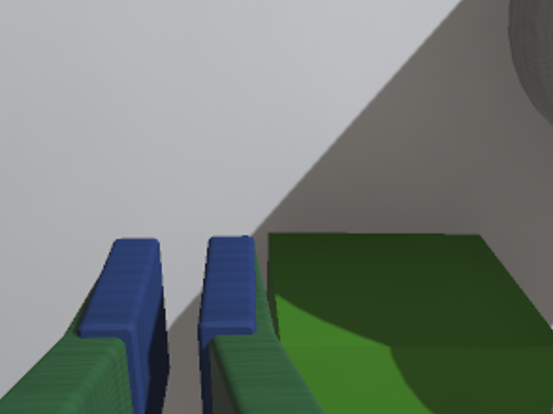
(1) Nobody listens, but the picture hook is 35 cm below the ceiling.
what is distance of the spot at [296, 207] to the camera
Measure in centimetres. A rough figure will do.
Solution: approx. 20 cm
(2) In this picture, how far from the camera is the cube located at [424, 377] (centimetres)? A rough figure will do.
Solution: approx. 15 cm
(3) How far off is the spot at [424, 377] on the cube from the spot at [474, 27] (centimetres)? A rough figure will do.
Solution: approx. 9 cm
